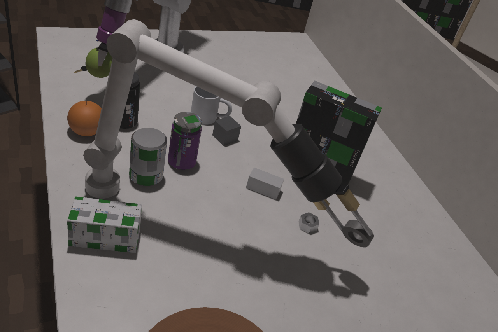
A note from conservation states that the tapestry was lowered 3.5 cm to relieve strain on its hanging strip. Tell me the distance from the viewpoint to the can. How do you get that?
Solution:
Physical size ≈ 7.1 cm
Endpoints: (130, 155), (165, 158)
Apparent size = sqrt((165 - 130)^2 + (158 - 155)^2) = 35 px
Focal length ≈ 520 px
Depth = focal length * physical size / apparent size = 520 * 7.1 / 35 = 105.5 cm
